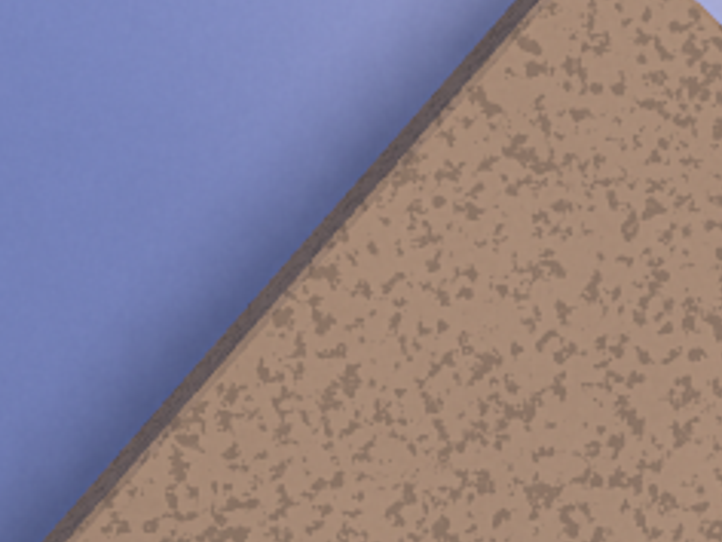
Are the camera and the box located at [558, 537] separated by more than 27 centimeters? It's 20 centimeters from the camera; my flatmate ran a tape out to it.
no
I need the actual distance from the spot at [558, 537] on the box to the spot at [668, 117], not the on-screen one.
~4.7 centimeters
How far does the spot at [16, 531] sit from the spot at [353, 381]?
~5.1 centimeters
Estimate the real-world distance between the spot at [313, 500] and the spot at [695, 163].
~5.5 centimeters
